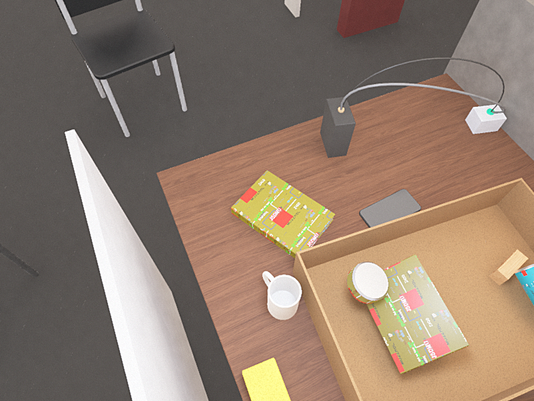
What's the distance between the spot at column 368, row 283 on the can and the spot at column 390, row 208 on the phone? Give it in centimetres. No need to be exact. 29
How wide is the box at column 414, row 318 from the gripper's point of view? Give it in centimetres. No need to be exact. 14
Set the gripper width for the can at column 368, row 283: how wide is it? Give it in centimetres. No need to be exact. 9
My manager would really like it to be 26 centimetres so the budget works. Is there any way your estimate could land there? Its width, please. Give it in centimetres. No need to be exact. 9
